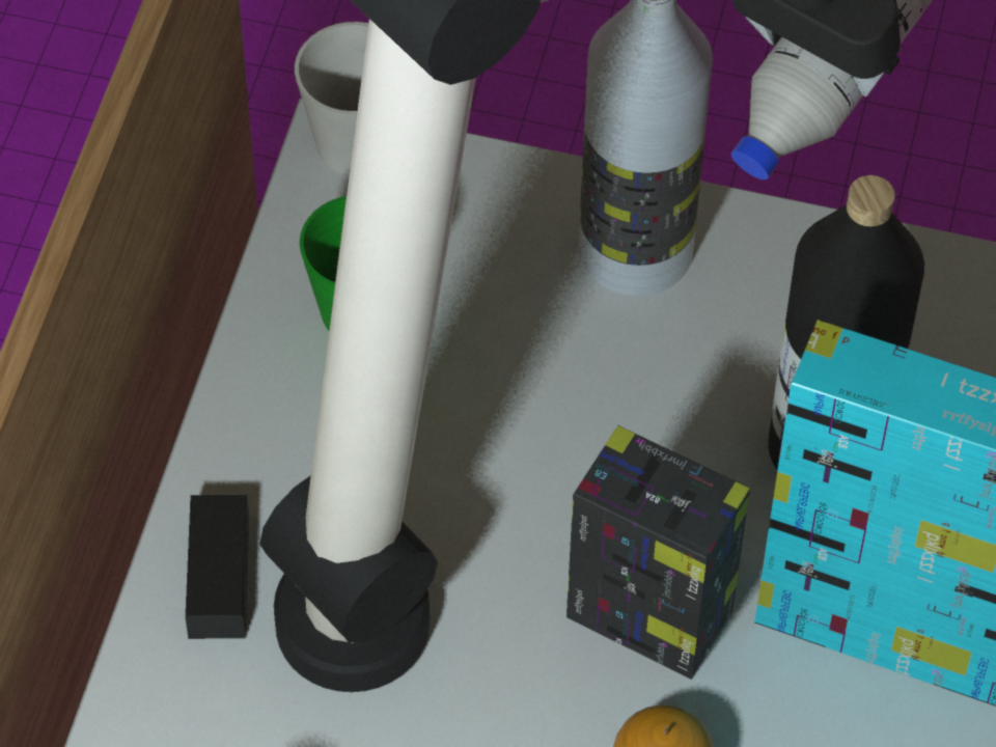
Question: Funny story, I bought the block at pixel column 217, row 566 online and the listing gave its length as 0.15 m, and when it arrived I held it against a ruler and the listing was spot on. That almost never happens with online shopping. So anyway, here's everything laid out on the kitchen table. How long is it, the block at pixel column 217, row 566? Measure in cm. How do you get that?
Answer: Real size ≈ 15.0 cm (from the question)
No estimate is needed, so the answer is 15.0 cm.
